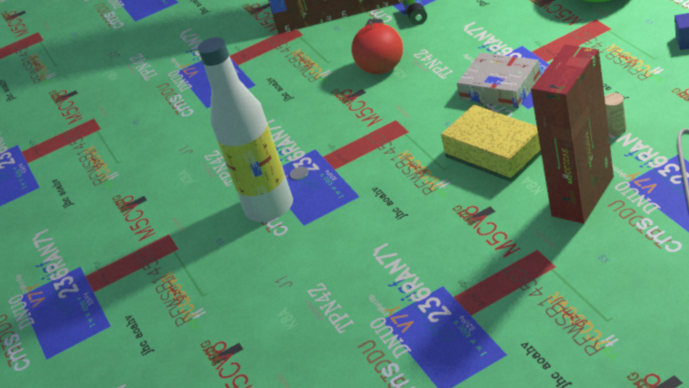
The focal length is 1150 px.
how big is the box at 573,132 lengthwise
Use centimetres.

19.2 cm

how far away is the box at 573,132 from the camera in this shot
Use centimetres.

117.5 cm

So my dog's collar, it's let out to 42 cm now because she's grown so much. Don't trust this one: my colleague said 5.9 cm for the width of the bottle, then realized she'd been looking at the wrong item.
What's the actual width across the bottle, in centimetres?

5.8 cm

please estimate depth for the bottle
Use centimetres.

128.4 cm

